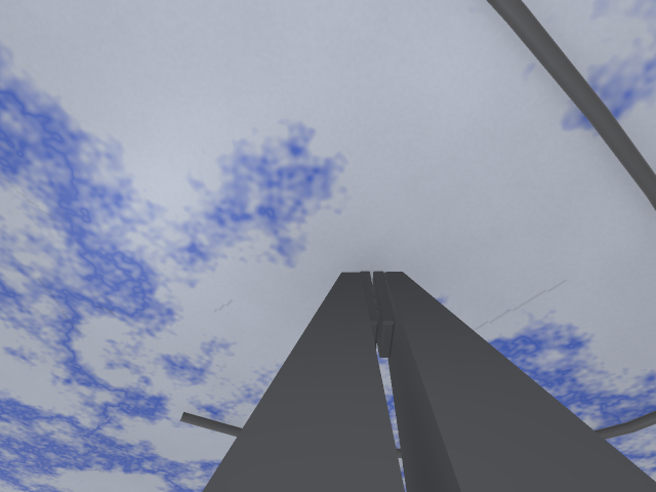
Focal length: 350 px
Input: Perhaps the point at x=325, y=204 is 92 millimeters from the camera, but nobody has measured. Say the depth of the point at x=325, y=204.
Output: 73 millimeters
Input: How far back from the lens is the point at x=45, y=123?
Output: 67 millimeters
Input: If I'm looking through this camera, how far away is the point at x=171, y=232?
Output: 79 millimeters
